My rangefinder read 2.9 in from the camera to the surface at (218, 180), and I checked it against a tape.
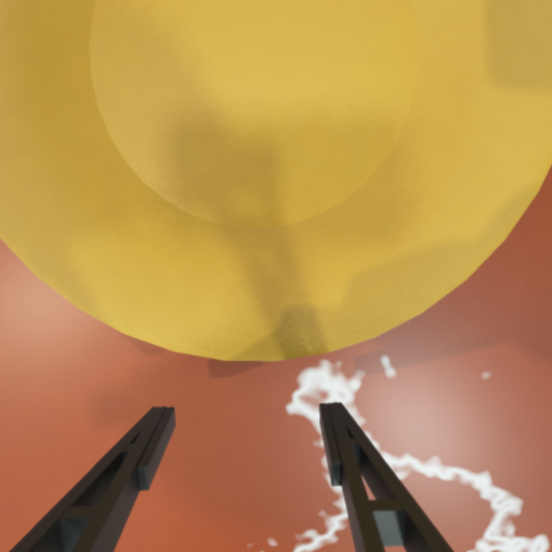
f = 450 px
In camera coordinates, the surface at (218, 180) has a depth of 2.9 in.
